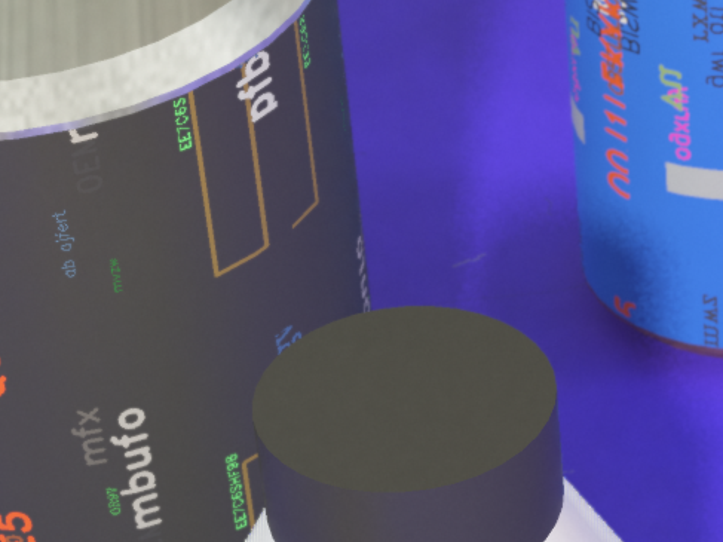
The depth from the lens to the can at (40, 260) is 343 mm.
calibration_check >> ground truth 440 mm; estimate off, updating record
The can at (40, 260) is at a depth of 440 mm.
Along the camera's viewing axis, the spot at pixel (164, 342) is 453 mm out.
